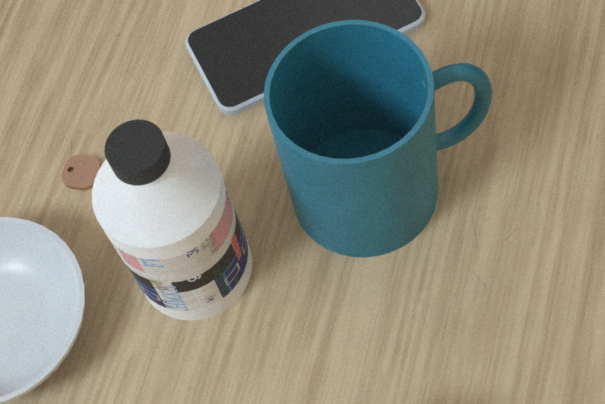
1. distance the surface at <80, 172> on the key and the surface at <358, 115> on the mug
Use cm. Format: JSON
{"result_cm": 17.9}
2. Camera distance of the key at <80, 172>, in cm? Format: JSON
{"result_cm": 71.3}
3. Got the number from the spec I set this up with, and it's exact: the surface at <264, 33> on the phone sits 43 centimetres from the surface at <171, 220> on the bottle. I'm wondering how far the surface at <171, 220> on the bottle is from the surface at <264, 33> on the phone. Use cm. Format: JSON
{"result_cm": 43}
